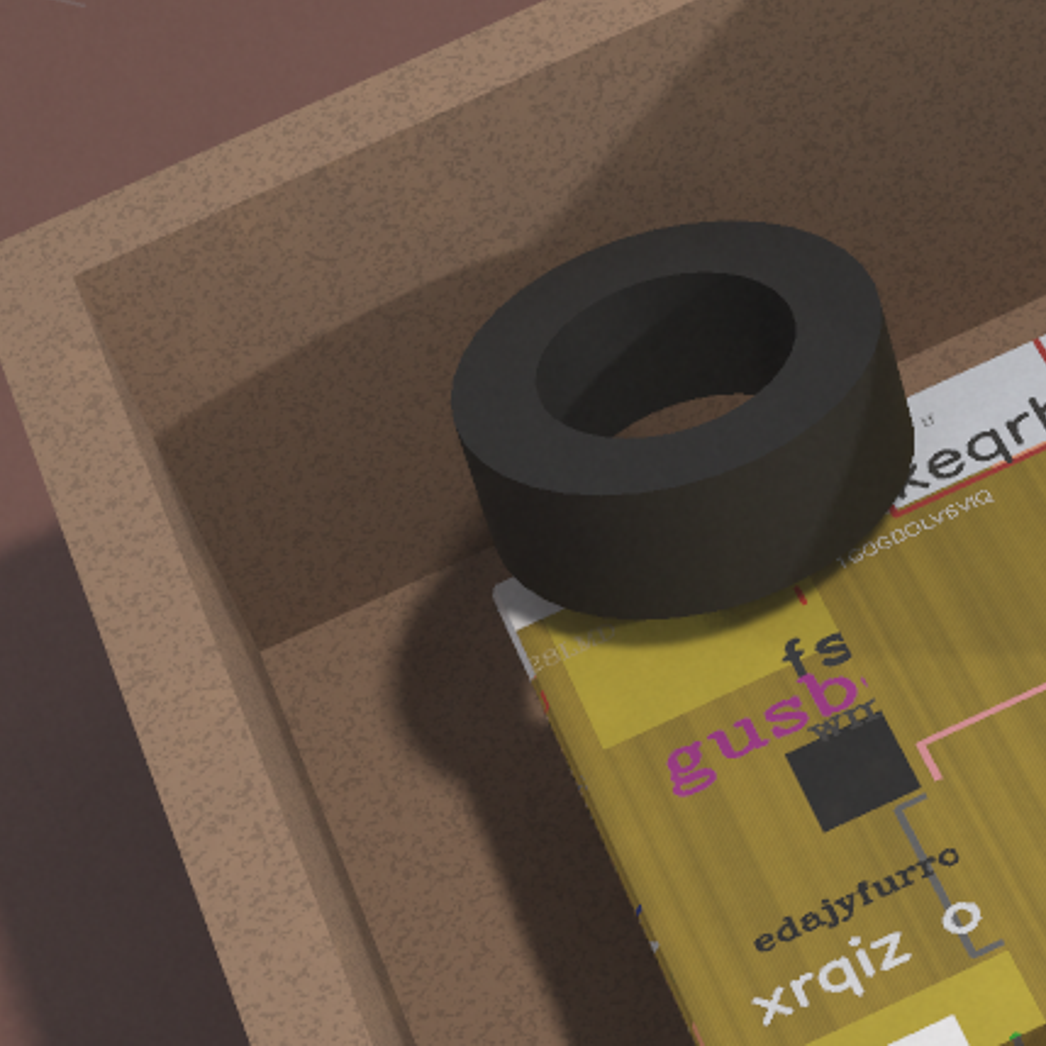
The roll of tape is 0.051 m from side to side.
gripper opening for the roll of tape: 0.051 m.
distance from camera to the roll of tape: 0.599 m.
